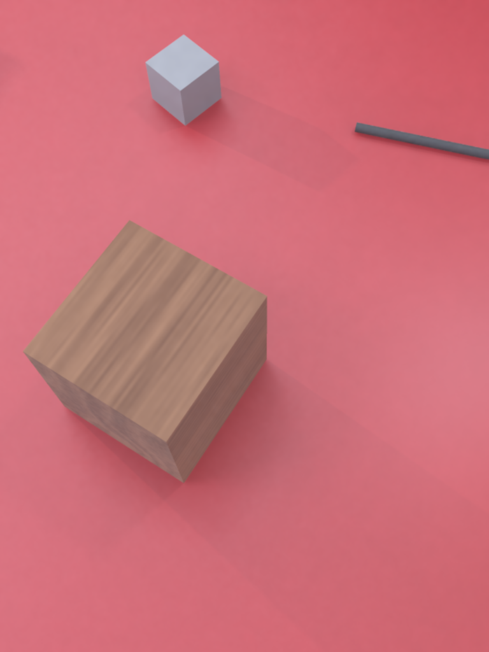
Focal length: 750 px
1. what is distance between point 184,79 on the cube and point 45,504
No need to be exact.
19 centimeters.
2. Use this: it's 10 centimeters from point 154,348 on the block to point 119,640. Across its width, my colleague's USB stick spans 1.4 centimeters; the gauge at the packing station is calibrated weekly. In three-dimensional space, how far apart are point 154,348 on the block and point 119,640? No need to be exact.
10 centimeters.
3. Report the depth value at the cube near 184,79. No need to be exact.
32 centimeters.
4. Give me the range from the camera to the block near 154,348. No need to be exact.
24 centimeters.
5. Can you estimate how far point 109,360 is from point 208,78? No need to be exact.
15 centimeters.
